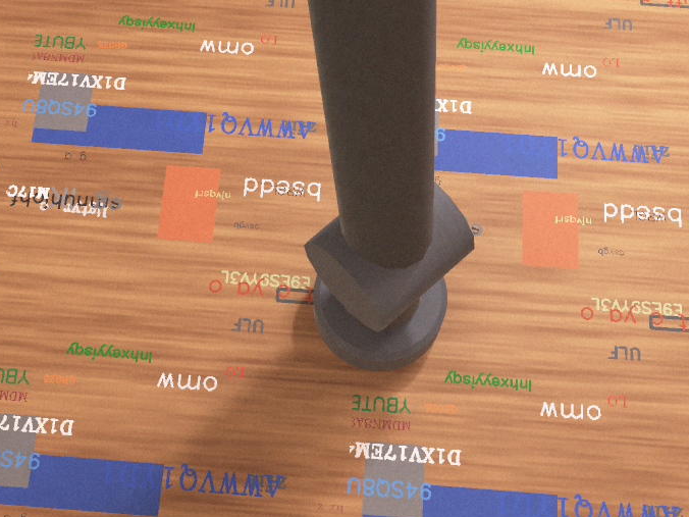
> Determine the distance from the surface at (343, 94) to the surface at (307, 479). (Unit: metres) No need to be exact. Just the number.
0.33
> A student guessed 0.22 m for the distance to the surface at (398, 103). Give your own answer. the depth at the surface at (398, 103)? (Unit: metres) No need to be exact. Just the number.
0.47
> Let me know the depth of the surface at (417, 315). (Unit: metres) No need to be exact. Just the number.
0.73
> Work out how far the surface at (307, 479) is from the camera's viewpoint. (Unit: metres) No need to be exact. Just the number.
0.73
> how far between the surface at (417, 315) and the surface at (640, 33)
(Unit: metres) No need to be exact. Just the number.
0.29
